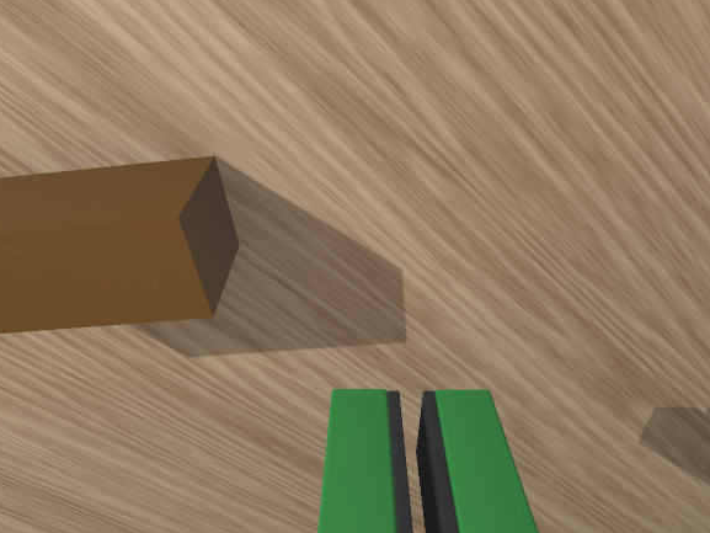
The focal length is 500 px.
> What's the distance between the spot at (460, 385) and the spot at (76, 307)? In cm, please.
12
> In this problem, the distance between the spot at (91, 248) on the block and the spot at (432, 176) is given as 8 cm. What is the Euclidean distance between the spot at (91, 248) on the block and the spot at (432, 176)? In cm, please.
8
